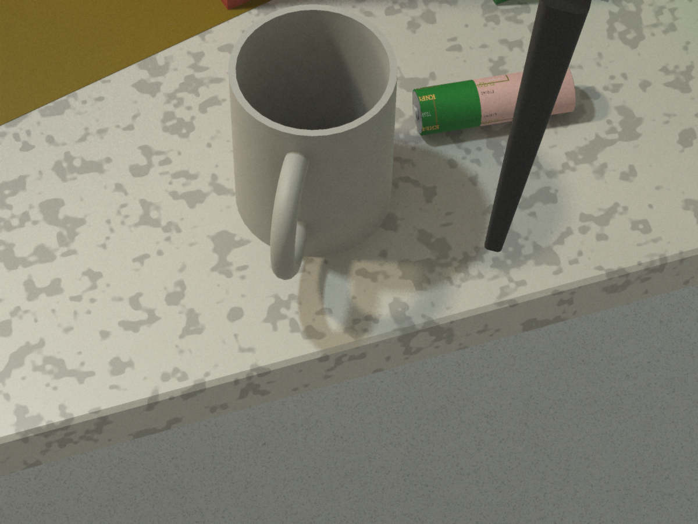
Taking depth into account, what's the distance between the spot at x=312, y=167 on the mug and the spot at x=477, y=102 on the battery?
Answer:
109 mm
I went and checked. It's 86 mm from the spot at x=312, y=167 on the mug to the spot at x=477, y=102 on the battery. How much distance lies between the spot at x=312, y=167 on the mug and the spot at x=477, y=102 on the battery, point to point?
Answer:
86 mm
